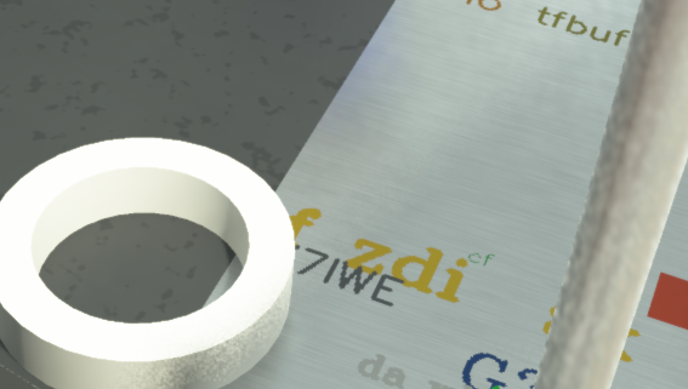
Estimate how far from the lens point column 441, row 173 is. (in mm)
574 millimetres
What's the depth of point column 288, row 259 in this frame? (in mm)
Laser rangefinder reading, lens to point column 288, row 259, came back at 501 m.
It looks closer to 501 millimetres, so I'd double-check that 501 m.
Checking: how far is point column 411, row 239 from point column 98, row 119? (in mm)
138 millimetres
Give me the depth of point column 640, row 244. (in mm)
271 millimetres
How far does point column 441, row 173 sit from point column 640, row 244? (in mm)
304 millimetres
